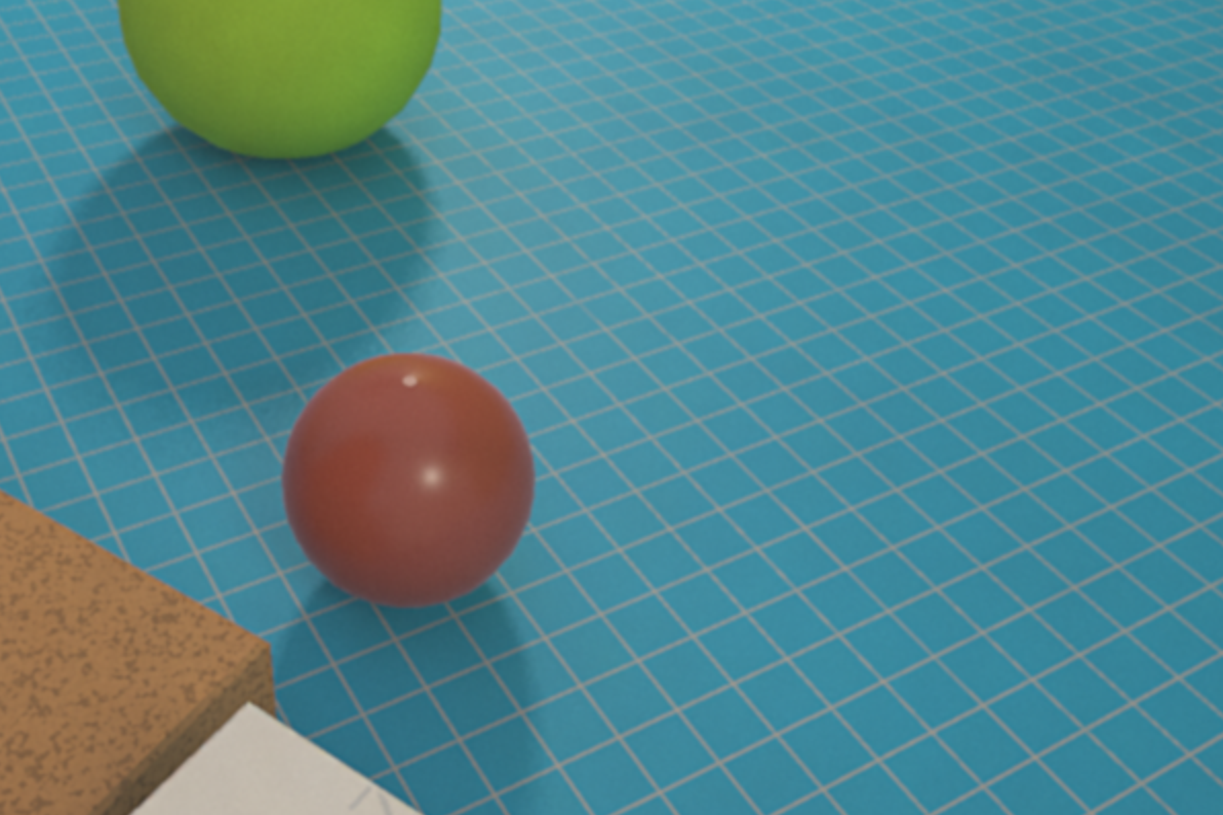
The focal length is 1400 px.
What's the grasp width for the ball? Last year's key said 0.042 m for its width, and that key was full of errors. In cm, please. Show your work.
Distance ~ 21.0 cm
Opposite edges: (282, 480), (534, 480)
Size in pixels = 534 - 282 = 252 px
Actual size = distance * size in pixels / focal length = 21.0 * 252 / 1400 = 3.8 cm
